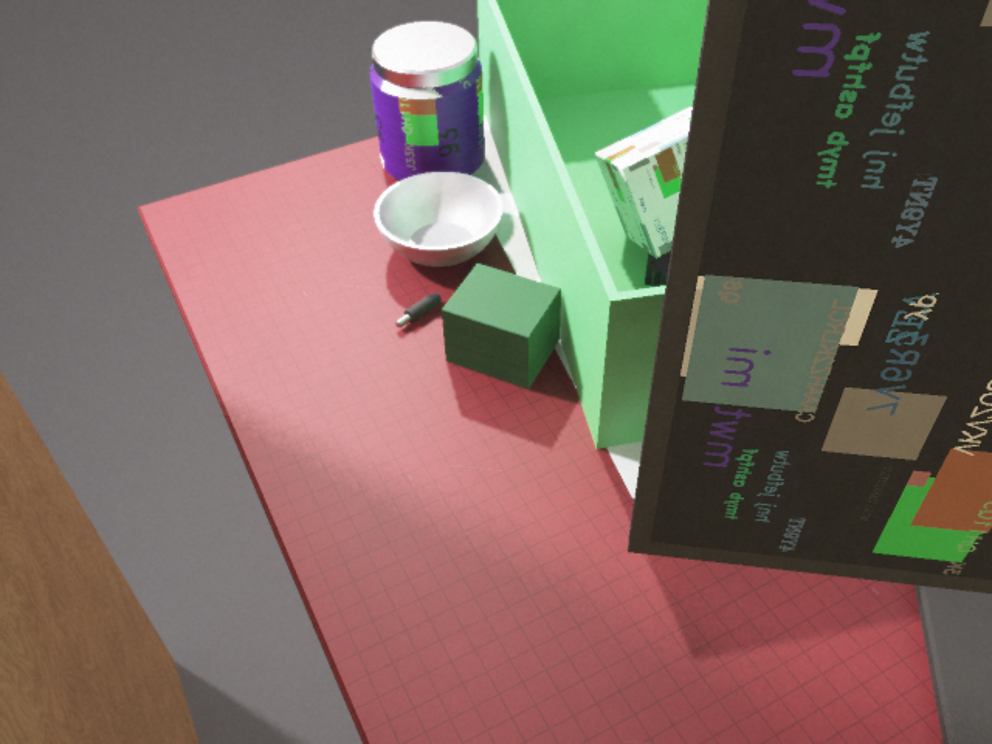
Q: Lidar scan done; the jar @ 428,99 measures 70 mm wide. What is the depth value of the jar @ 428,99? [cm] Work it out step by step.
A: True size ≈ 7.0 cm (as stated)
Opposite edges: (374, 104), (482, 94)
Apparent size = √((482 − 374)² + (104 − 94)²) = 108 px
Focal length ≈ 920 px
Depth = focal length × true size / apparent size = 920 × 7.0 / 108 = 59.6 cm
